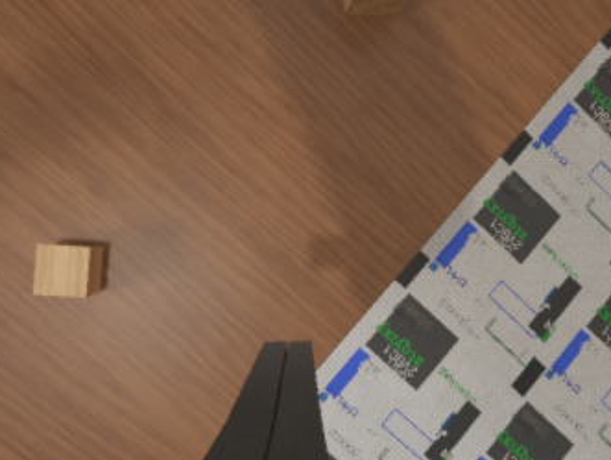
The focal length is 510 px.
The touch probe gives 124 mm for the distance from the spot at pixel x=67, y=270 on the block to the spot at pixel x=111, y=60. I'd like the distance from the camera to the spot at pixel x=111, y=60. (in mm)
300 mm
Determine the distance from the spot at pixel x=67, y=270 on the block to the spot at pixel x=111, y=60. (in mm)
124 mm
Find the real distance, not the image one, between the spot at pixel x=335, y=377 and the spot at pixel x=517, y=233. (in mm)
368 mm
